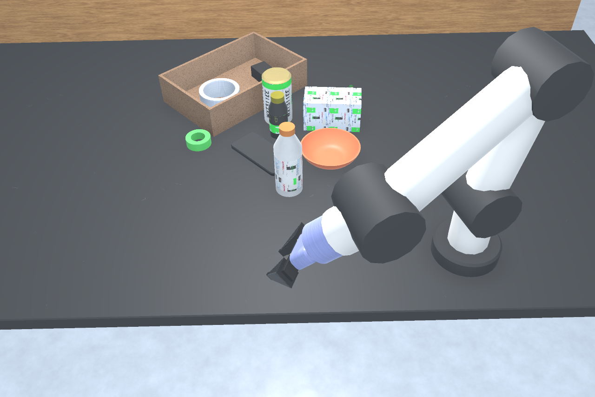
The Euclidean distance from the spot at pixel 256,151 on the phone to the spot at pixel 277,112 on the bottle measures 9.5 centimeters.
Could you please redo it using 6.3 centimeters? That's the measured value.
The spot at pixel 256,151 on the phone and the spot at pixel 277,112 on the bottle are 6.3 centimeters apart.
